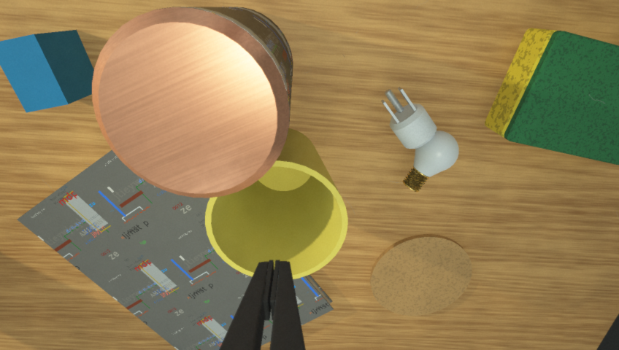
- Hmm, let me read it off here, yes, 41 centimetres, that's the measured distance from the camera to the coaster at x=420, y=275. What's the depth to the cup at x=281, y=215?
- 32.5 centimetres
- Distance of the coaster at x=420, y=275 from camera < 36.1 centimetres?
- No
